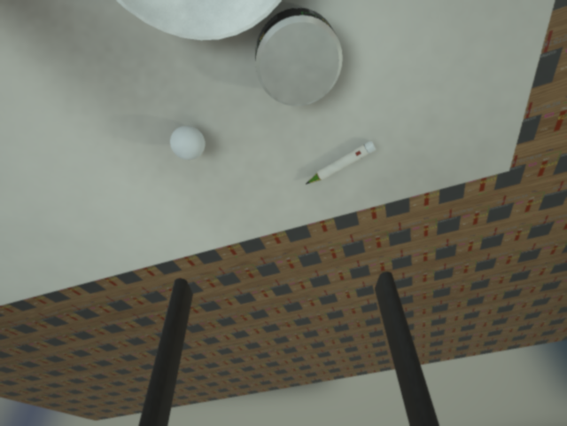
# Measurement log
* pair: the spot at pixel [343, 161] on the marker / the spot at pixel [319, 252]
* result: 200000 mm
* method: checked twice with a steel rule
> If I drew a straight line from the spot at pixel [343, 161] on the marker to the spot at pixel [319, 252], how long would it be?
It looks closer to 1744 mm, so I'd double-check that 200000 mm.
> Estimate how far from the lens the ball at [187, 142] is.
354 mm
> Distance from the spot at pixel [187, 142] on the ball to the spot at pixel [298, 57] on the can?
151 mm
